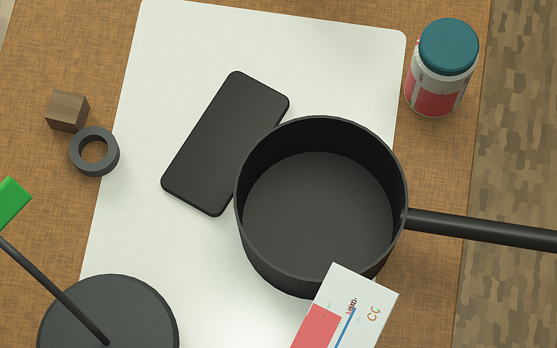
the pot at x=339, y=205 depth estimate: 1.096 m.
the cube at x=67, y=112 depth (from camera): 1.1 m.
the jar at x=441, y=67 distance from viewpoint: 1.018 m.
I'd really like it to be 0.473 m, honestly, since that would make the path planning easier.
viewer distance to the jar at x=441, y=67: 1.018 m.
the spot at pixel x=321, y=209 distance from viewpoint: 1.095 m.
